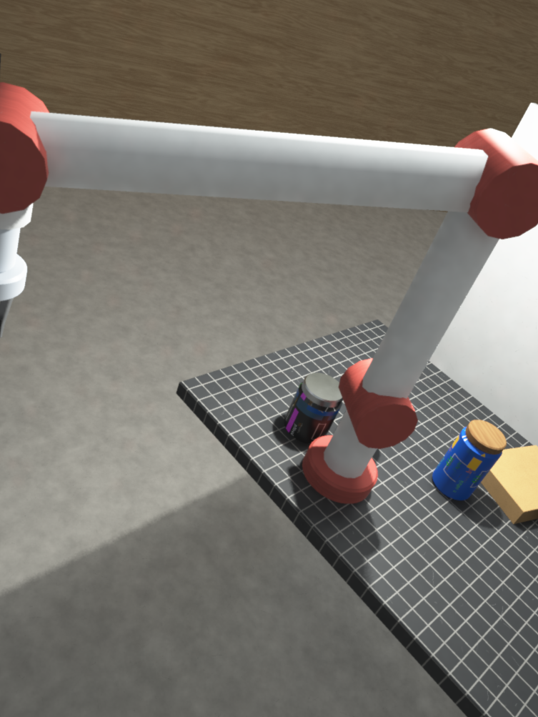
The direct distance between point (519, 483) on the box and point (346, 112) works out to 360 centimeters.
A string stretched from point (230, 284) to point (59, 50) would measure 148.2 centimeters.
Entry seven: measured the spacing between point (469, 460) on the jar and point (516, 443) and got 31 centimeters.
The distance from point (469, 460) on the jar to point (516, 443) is 31 centimeters.
